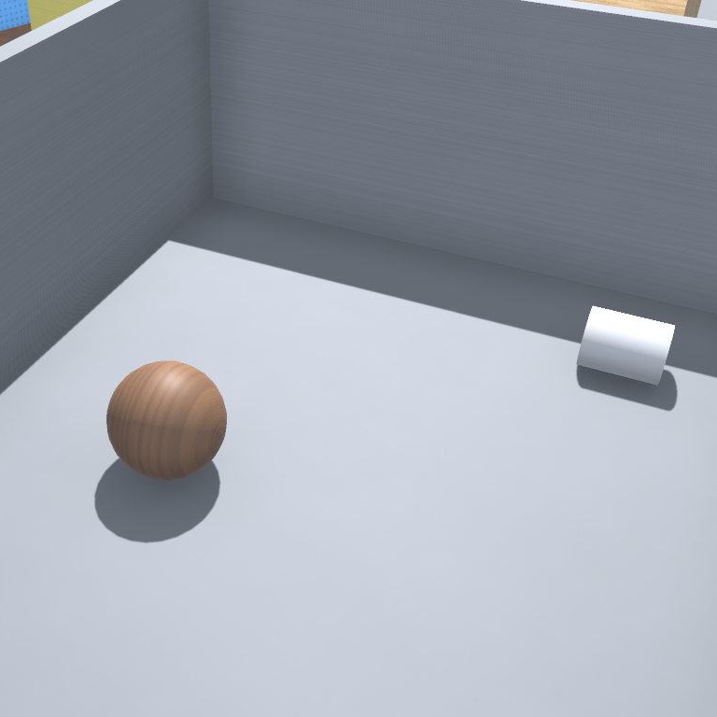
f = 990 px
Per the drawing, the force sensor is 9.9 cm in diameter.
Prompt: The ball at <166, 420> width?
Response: 5 cm

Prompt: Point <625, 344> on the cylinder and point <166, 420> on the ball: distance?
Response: 25 cm

